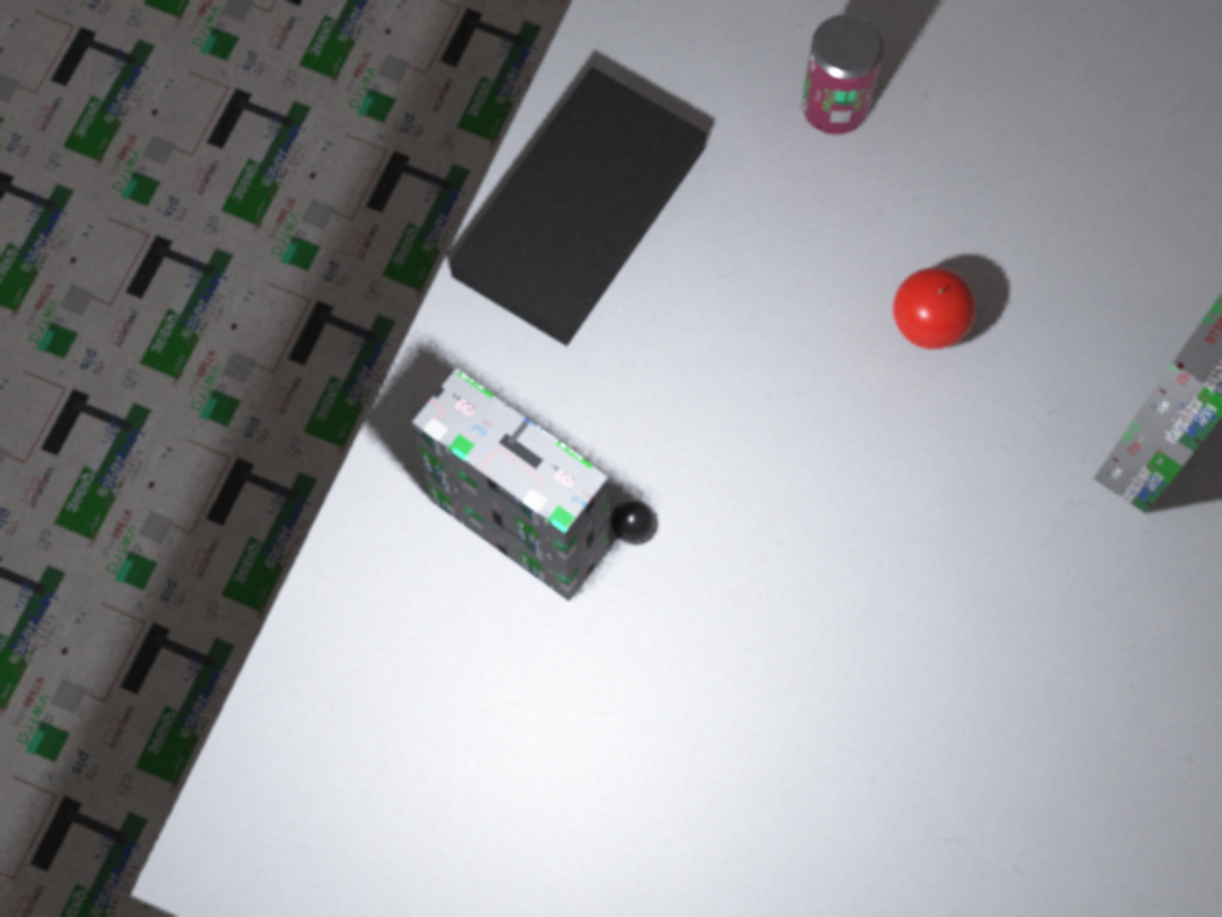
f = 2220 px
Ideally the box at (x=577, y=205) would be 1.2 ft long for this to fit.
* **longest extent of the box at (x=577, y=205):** 0.8 ft
